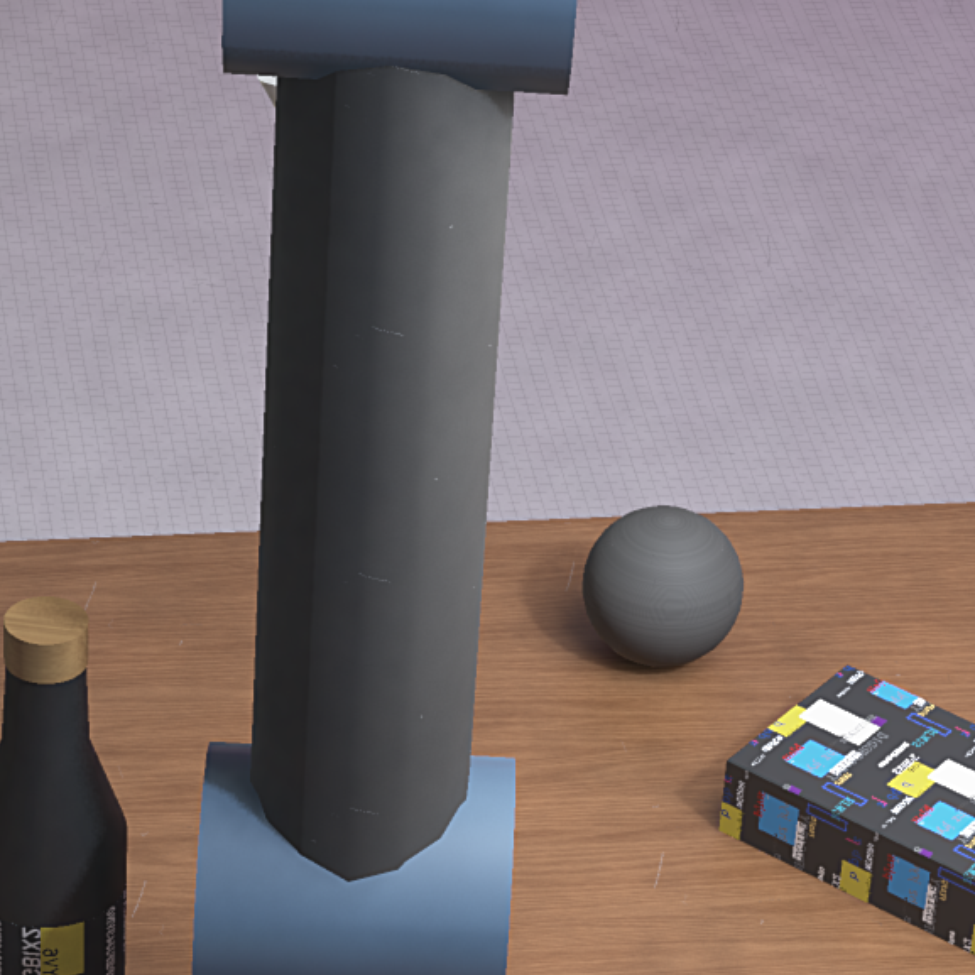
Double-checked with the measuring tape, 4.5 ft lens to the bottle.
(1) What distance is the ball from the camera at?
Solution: 5.3 ft.
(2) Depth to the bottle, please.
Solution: 4.5 ft.
